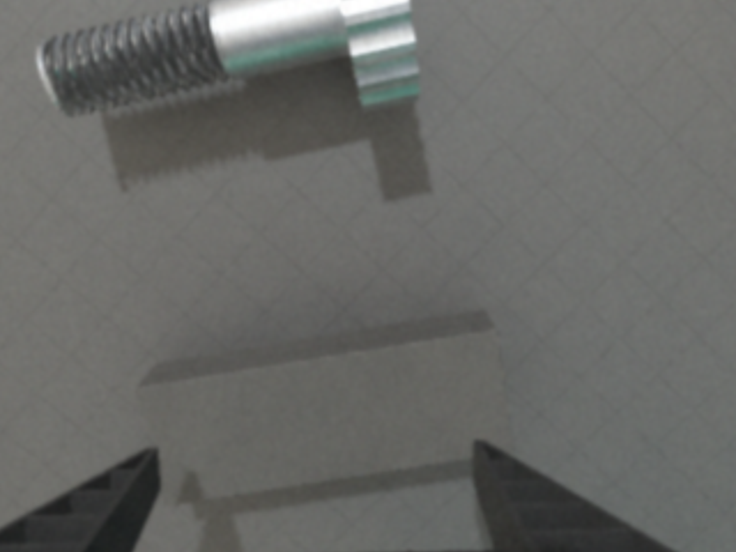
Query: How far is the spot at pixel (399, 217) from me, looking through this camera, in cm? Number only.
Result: 19.7
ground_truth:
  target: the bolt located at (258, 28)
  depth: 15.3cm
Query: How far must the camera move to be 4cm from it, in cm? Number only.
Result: 11.3
